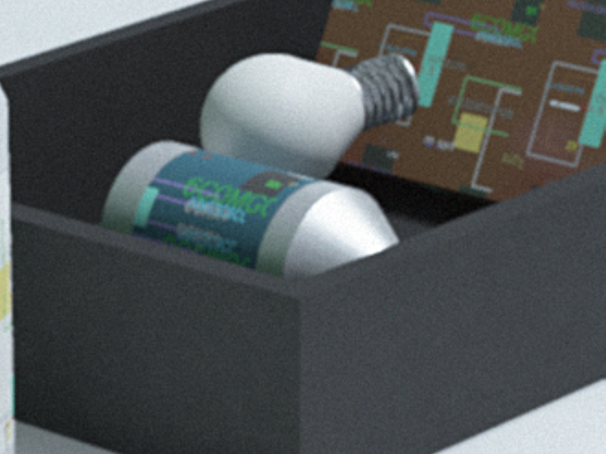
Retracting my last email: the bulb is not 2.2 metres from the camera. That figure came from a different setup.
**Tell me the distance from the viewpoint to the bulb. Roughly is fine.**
1.7 metres

